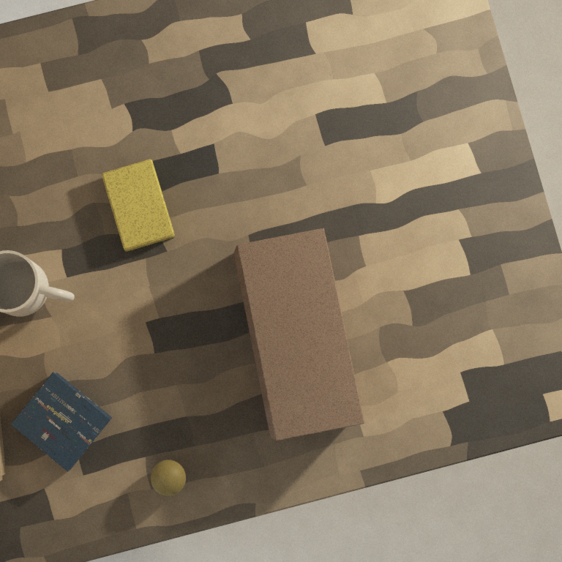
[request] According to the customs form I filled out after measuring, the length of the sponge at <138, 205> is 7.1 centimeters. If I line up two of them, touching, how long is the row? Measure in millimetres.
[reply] That would be 142 millimeters.
